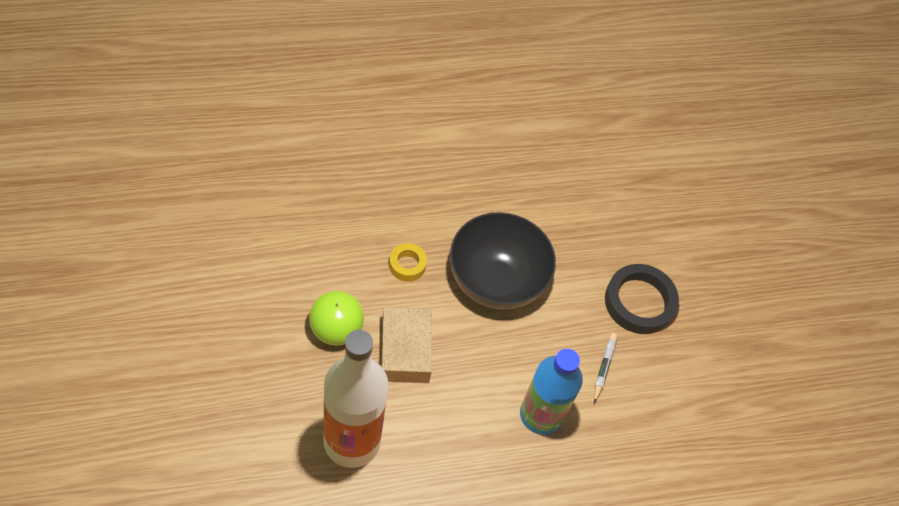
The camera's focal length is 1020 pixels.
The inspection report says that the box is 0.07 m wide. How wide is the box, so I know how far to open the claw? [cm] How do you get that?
Physical size = 7.0 cm (from the question)
There's nothing to calculate: the width is 7.0 cm.
